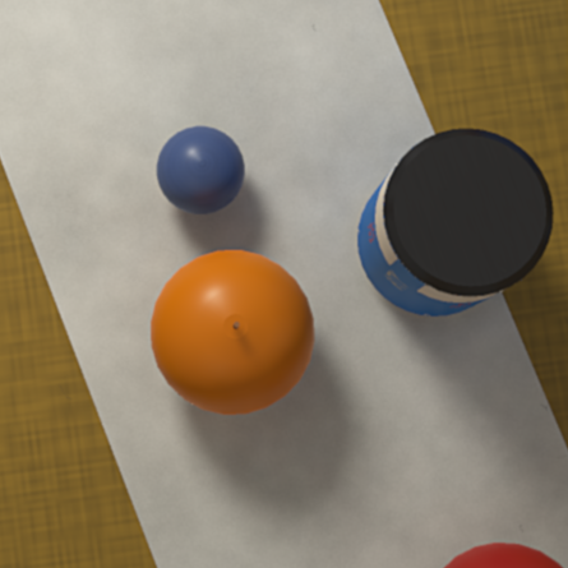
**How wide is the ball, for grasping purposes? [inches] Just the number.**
1.6

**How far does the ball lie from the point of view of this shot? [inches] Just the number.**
34.8

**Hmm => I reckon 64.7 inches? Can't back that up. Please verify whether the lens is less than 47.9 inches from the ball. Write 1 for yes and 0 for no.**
1

